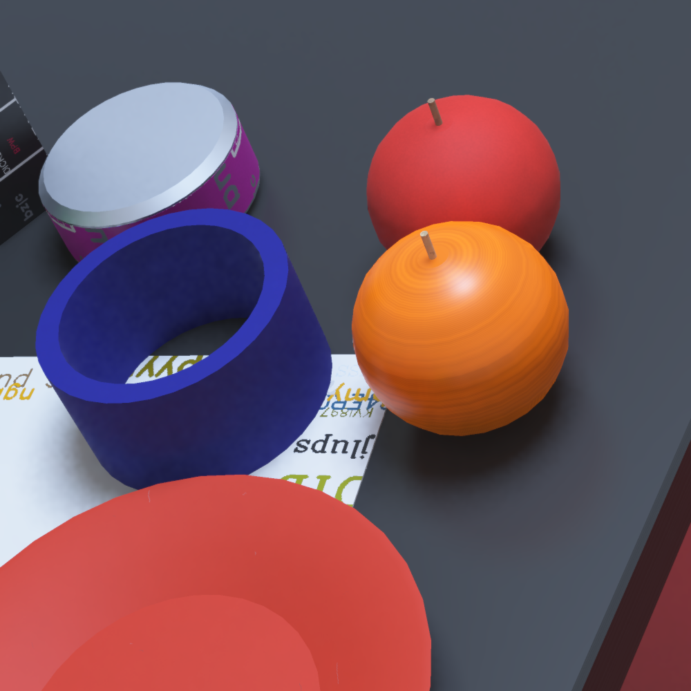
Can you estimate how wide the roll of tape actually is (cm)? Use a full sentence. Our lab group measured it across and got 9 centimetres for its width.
The span of the roll of tape from edge to edge is 9 centimetres.

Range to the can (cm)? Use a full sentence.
The can is at a depth of 69.9 centimetres.

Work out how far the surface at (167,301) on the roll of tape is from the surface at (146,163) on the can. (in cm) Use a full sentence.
Between the surface at (167,301) on the roll of tape and the surface at (146,163) on the can, the distance is 6.6 centimetres.

